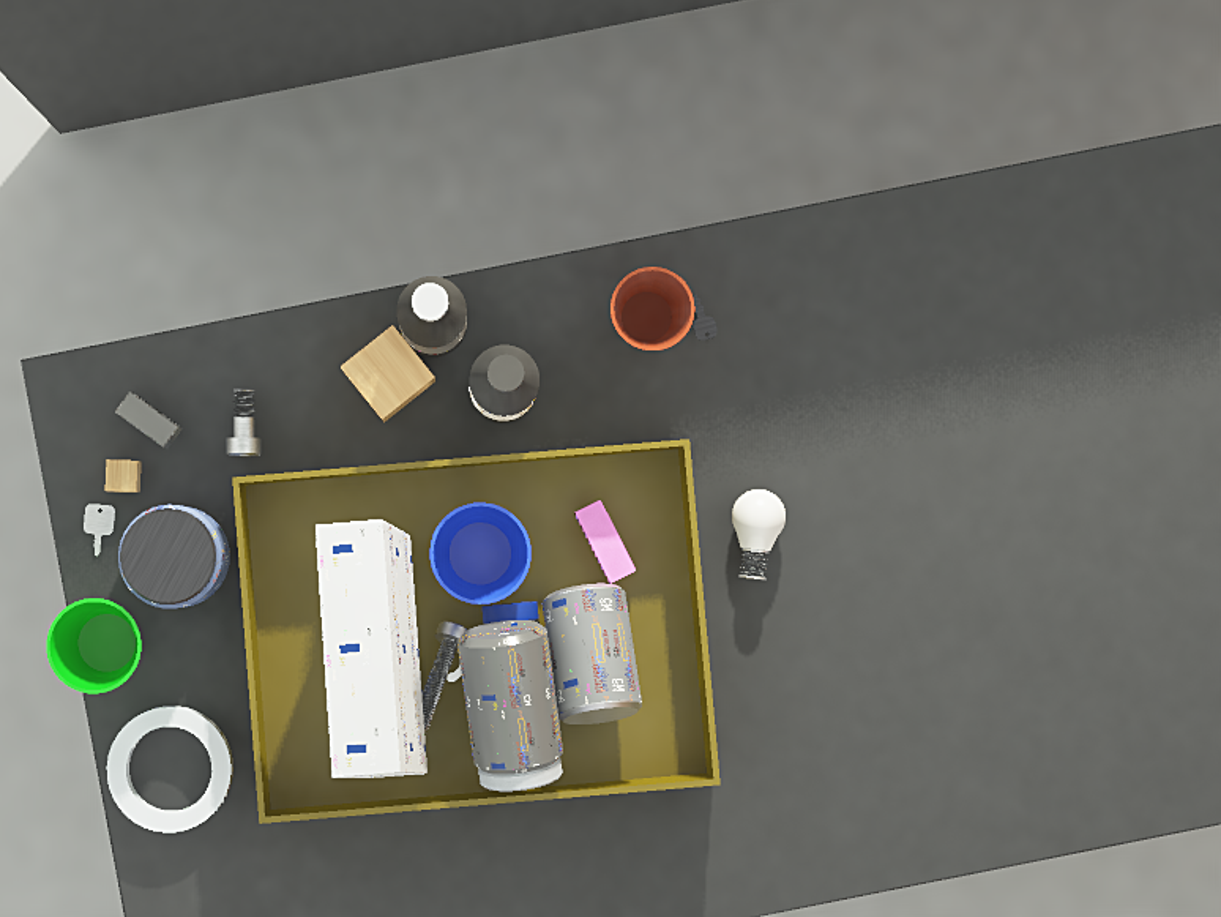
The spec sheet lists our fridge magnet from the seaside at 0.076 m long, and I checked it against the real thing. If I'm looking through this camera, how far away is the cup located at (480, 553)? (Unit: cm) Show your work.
Physical size ≈ 8.7 cm
Edge pixels: (431, 553), (530, 553)
Size in the image = 530 - 431 = 99 px
Focal length ≈ 2890 px
Distance = focal length * physical size / size in the image = 2890 * 8.7 / 99 = 254.0 cm
